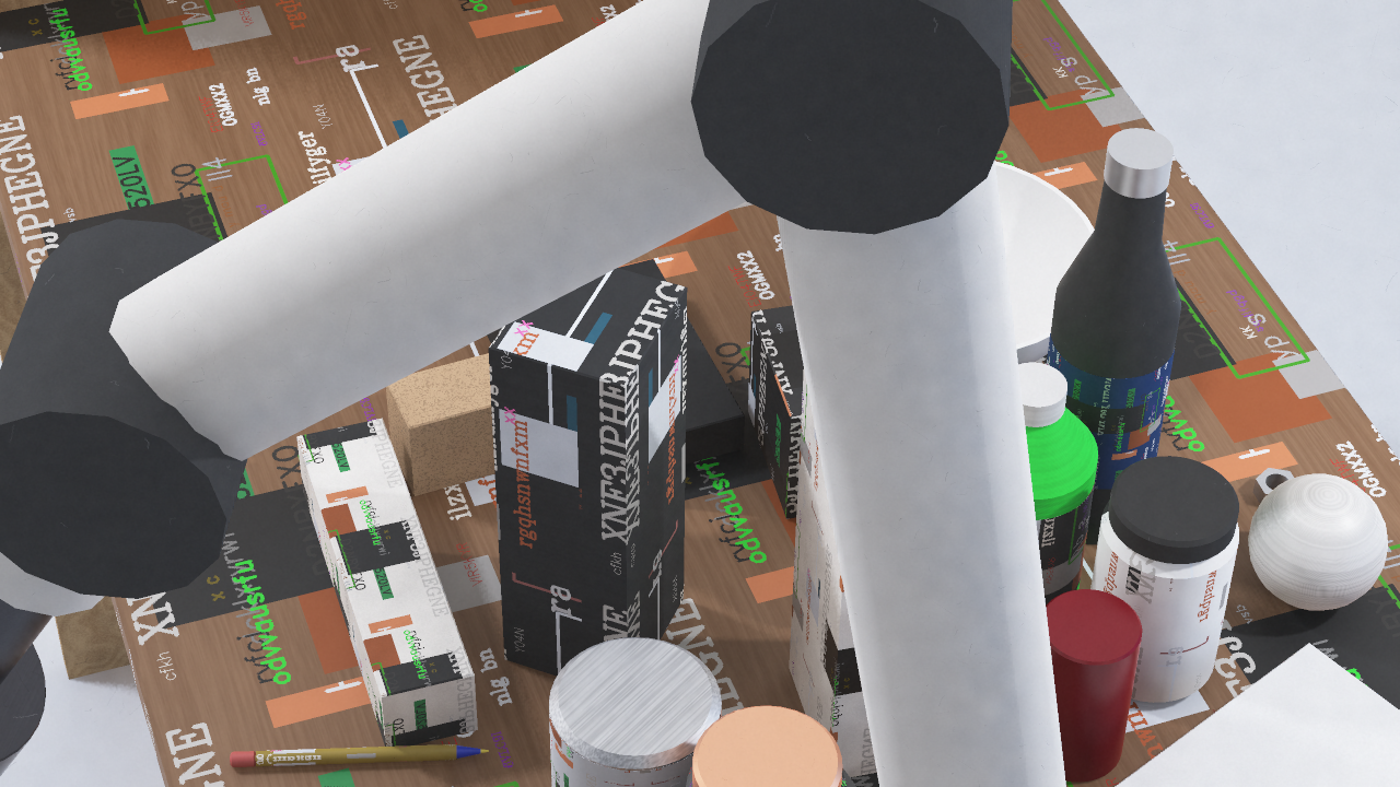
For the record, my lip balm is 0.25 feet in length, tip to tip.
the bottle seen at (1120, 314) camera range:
5 feet
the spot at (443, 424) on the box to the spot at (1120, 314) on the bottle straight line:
1 foot
